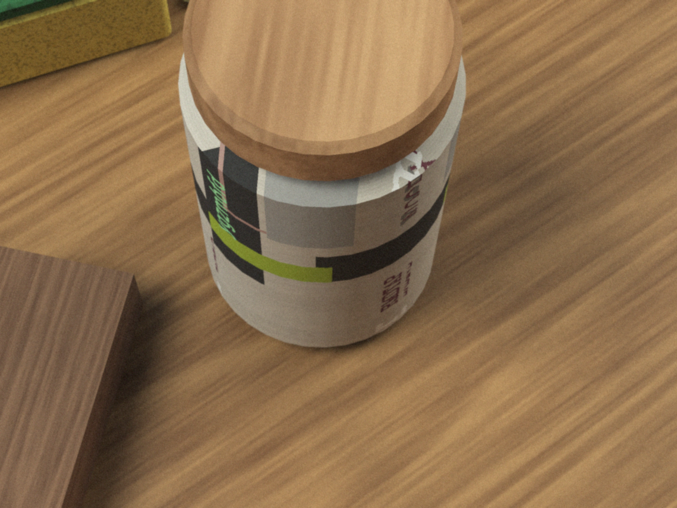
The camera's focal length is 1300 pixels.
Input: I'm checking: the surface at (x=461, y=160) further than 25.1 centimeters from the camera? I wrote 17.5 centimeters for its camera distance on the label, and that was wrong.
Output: Yes.
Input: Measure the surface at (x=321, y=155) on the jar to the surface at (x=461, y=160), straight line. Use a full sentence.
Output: Between the surface at (x=321, y=155) on the jar and the surface at (x=461, y=160), the distance is 12.9 centimeters.
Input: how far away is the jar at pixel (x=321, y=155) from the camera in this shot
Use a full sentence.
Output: The jar at pixel (x=321, y=155) is at a depth of 26 centimeters.
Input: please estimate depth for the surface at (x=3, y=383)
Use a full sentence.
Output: Measured from the camera, the surface at (x=3, y=383) is 32.9 centimeters away.
